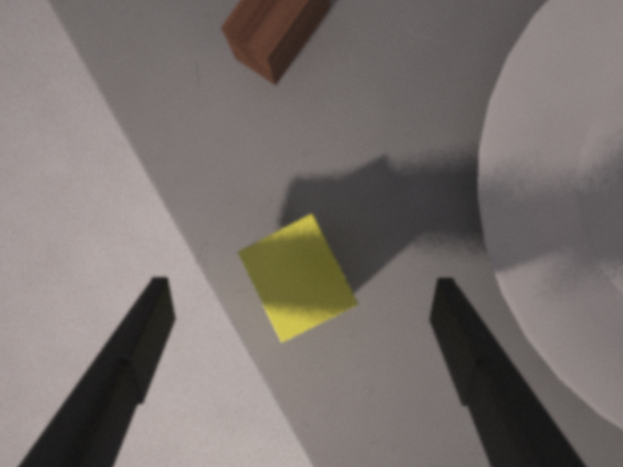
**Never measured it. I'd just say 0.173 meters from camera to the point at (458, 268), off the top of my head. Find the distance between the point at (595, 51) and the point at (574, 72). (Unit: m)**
0.013 meters

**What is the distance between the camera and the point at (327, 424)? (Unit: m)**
0.193 meters

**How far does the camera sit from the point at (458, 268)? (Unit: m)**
0.195 meters

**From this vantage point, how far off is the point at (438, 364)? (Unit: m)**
0.193 meters

